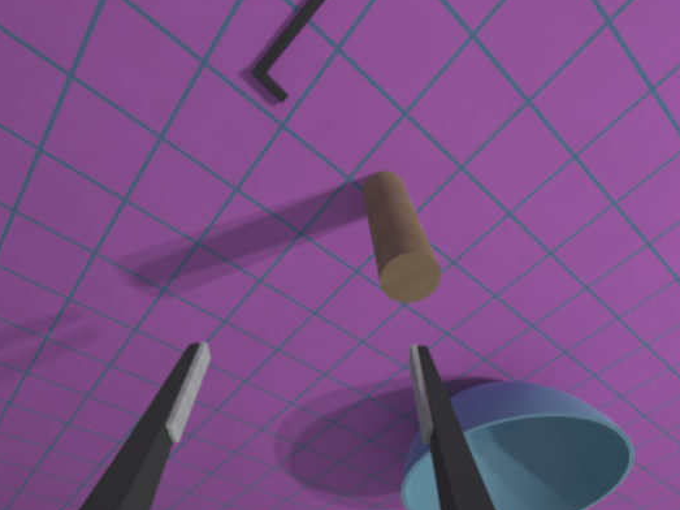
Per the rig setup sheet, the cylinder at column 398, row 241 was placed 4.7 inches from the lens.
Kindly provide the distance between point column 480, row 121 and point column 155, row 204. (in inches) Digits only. 5.6
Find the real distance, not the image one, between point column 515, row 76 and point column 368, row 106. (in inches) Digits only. 2.2
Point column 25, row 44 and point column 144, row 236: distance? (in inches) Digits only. 3.1
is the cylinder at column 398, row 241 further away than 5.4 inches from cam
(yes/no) no
